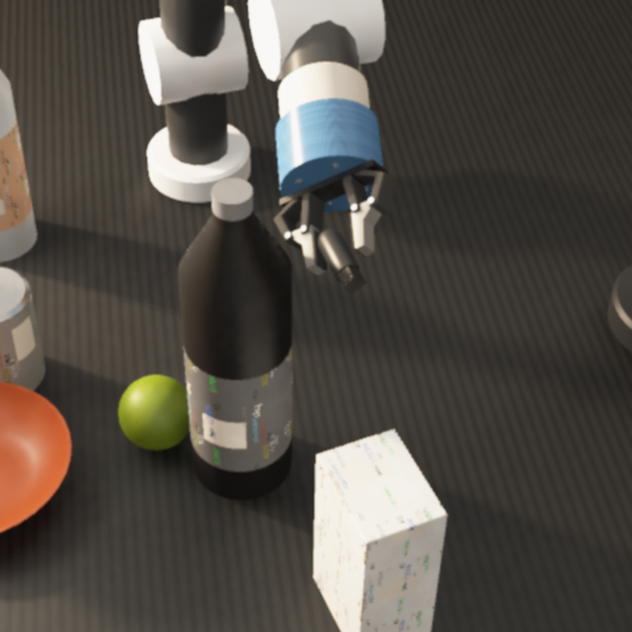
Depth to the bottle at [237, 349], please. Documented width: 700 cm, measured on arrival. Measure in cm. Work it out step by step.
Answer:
700 cm can't be right, so I'll go by the picture.
Physical size ≈ 8.5 cm
Opposite edges: (183, 339), (292, 339)
Apparent size = 292 − 183 = 109 px
Focal length ≈ 1320 px
Distance = focal length × physical size / apparent size = 1320 × 8.5 / 109 = 102.9 cm
